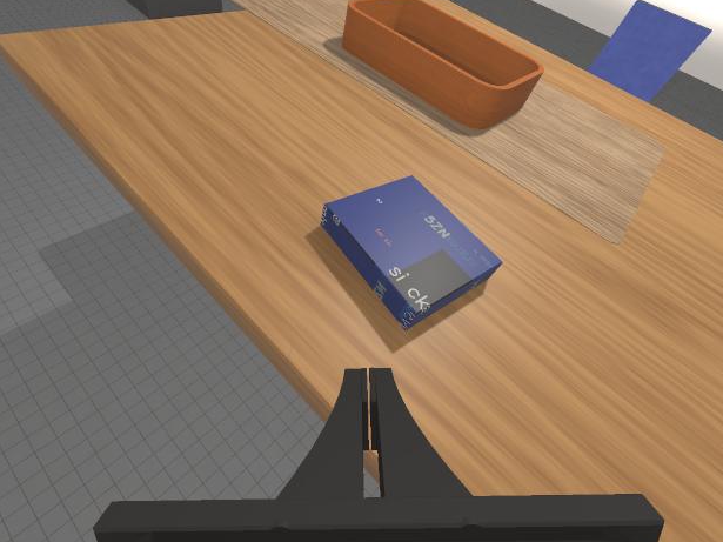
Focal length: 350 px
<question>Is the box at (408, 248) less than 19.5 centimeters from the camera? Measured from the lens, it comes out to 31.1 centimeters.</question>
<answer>no</answer>
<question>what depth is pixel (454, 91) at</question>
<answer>51.2 centimeters</answer>
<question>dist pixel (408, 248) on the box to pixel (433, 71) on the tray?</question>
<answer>35.3 centimeters</answer>
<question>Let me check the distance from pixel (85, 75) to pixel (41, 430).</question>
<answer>93.4 centimeters</answer>
